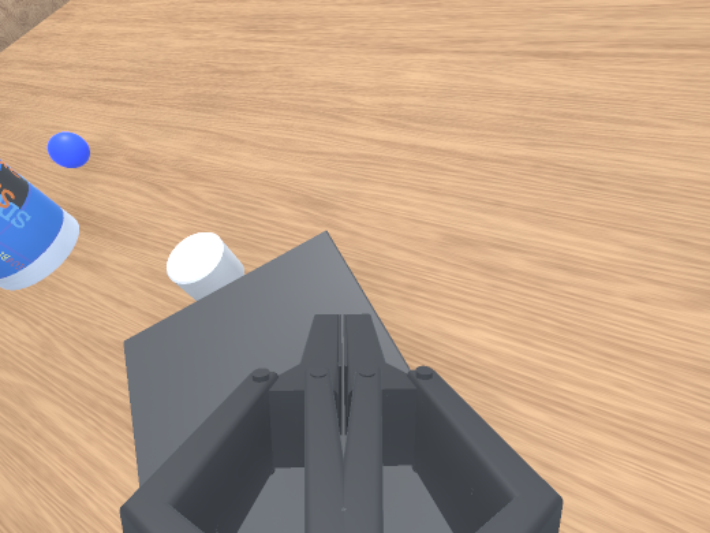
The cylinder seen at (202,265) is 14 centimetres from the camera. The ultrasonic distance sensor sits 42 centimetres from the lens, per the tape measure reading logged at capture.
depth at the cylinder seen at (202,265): 14 centimetres.
